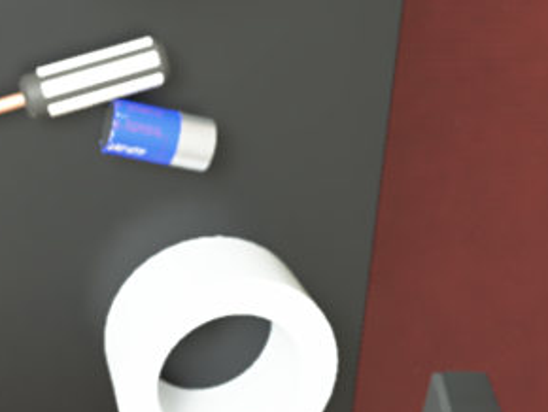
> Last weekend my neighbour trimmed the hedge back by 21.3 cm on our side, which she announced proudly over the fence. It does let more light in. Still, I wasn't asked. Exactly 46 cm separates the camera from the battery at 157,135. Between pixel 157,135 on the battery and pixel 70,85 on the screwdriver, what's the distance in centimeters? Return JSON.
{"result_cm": 5.5}
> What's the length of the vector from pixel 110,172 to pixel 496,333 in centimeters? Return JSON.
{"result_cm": 126.2}
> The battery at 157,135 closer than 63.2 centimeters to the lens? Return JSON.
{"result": true}
